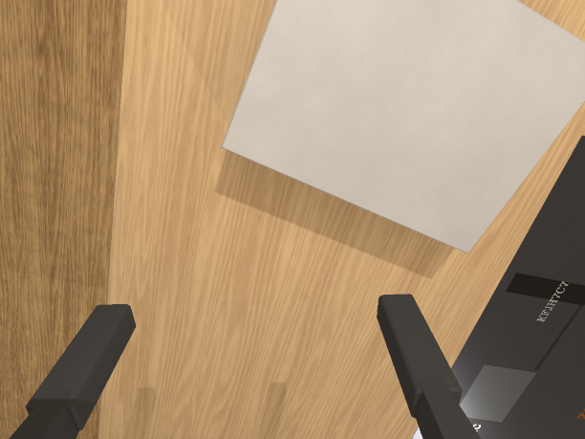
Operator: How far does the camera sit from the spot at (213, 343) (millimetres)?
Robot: 306
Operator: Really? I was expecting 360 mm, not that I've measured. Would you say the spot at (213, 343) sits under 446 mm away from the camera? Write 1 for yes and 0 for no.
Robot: 1
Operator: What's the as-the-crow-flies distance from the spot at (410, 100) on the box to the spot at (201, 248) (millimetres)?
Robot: 175
